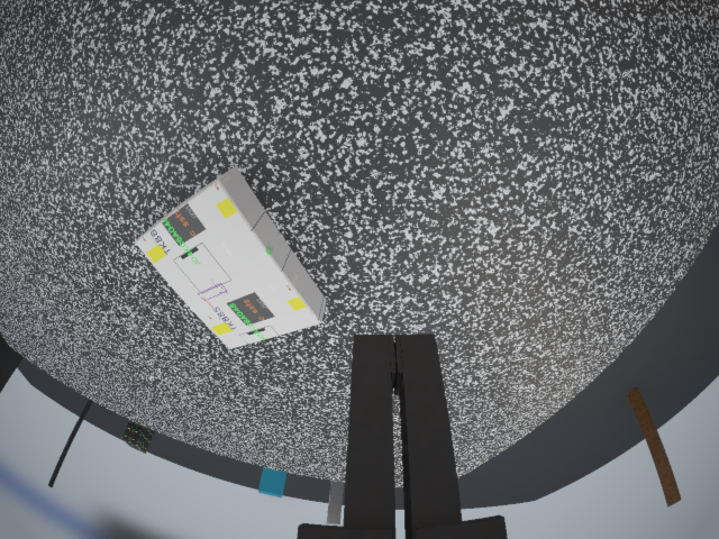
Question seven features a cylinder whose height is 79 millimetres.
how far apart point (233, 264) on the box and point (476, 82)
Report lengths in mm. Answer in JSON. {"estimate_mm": 149}
